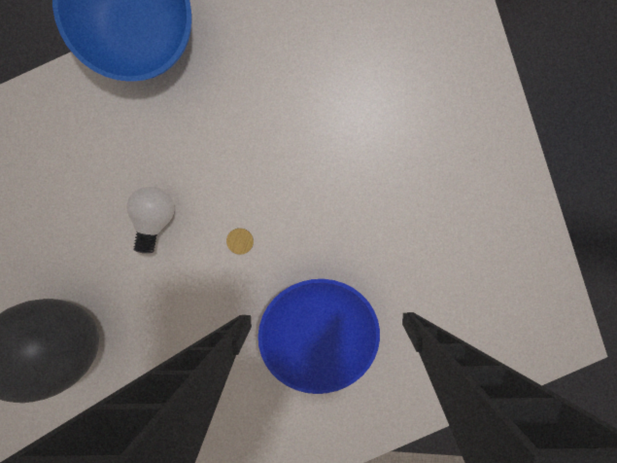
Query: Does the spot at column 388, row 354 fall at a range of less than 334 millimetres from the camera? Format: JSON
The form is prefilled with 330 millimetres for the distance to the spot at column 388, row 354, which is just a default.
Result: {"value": true}
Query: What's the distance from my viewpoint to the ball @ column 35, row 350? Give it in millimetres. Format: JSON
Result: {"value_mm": 210}
